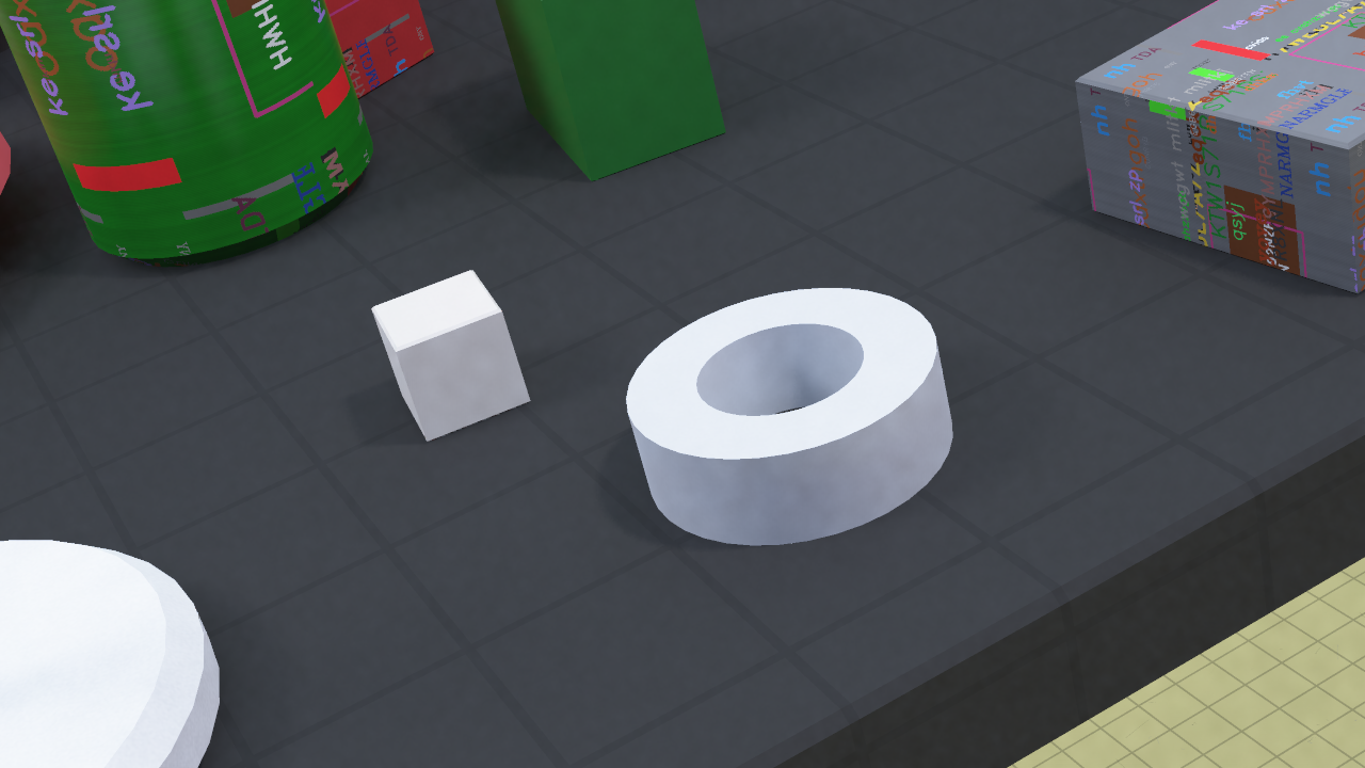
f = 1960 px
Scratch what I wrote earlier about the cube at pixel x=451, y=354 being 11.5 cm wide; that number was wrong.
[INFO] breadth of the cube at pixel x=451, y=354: 2.5 cm
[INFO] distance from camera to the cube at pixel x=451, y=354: 40.4 cm
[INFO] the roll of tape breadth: 5.7 cm
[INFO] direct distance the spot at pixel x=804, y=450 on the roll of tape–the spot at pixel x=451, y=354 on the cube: 9.5 cm
